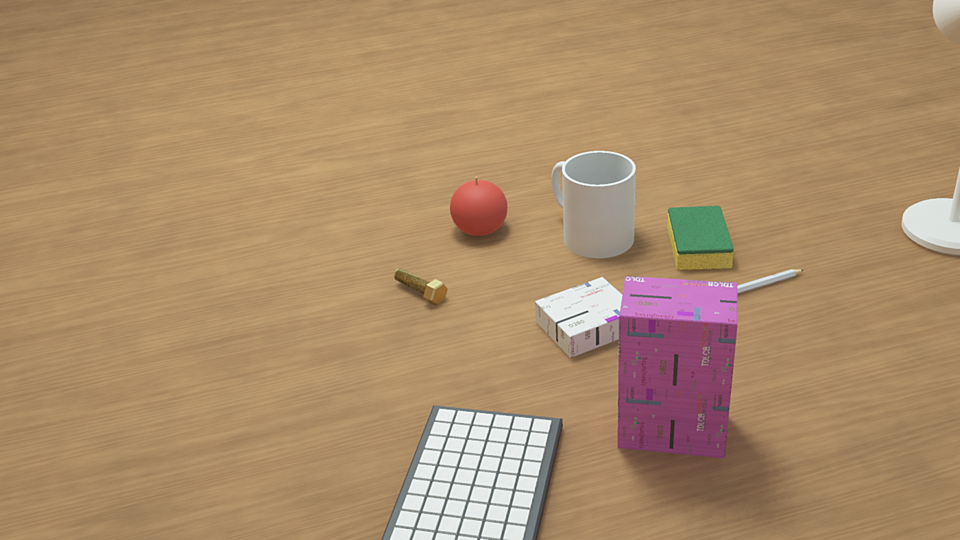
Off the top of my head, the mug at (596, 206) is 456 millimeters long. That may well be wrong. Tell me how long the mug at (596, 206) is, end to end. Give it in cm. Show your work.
Depth ≈ 121.7 cm
Endpoints: (593, 151), (593, 258)
Span in pixels = 258 − 151 = 107 px
Focal length ≈ 1000 px
Real span = depth × span in pixels ÷ focal length = 121.7 × 107 ÷ 1000 = 13.0 cm
